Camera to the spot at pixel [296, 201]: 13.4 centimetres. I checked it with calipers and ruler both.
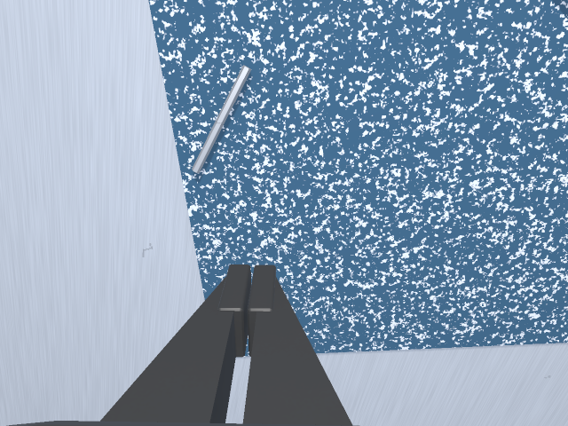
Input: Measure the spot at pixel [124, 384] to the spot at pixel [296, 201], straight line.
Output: 11.7 centimetres
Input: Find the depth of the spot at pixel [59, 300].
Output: The depth is 15.4 centimetres.
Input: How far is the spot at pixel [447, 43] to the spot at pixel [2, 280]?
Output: It comes to 18.2 centimetres.
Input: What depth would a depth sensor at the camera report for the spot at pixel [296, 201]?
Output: 13.4 centimetres from the camera.
